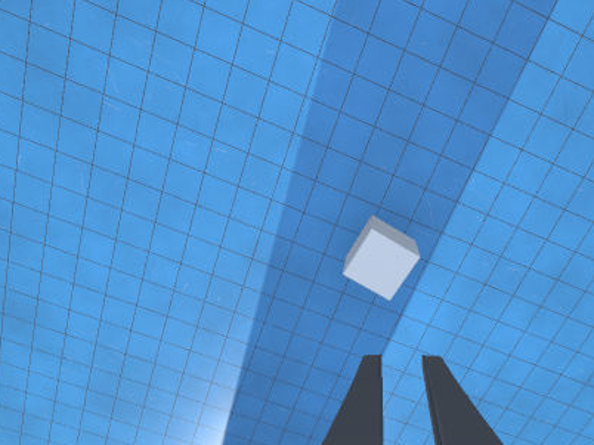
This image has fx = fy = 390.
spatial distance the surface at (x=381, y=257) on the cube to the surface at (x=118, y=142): 0.159 m
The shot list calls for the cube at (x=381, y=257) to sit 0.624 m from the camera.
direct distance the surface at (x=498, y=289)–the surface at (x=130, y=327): 0.24 m
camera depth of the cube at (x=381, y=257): 0.197 m
